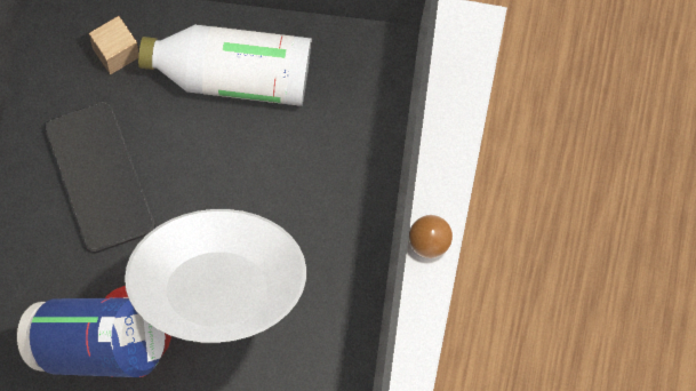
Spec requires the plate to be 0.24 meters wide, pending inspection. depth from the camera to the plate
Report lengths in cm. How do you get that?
Real span ~ 15.0 cm
Opposite edges: (126, 276), (305, 276)
Apparent span = 305 - 126 = 179 px
Focal length ~ 1460 px
Depth = focal length * real span / apparent span = 1460 * 15.0 / 179 = 122.3 cm
